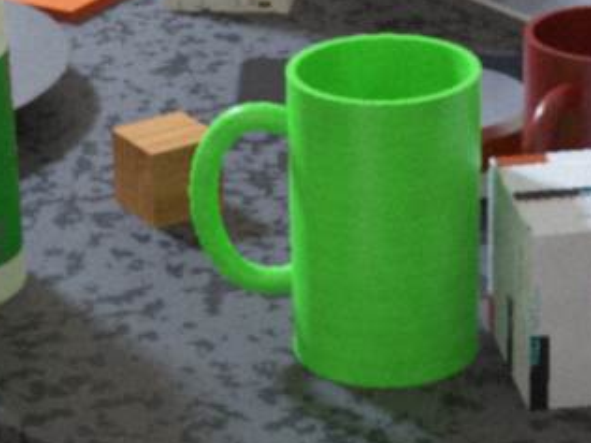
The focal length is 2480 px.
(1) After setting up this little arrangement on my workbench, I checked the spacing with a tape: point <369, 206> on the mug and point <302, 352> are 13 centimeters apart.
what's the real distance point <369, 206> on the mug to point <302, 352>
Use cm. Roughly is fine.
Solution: 13 centimeters
